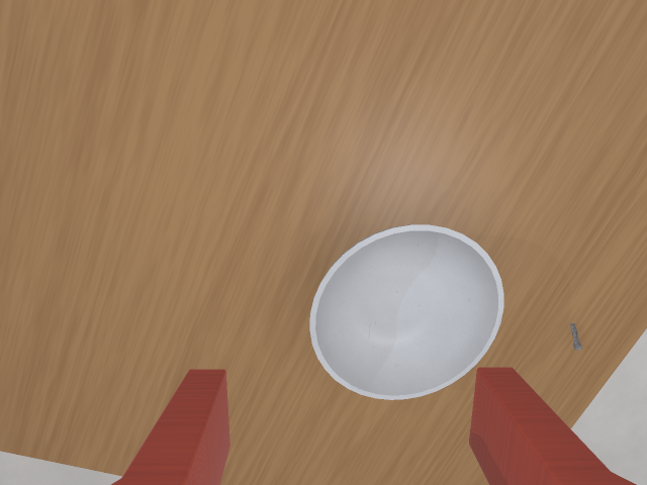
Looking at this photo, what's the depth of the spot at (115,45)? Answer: about 7.4in
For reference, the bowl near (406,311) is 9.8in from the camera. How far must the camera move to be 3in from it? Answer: 6.8in
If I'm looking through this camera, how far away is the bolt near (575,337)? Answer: about 10.7in
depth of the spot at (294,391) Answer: about 10.4in
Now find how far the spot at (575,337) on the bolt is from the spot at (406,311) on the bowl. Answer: about 4.6in
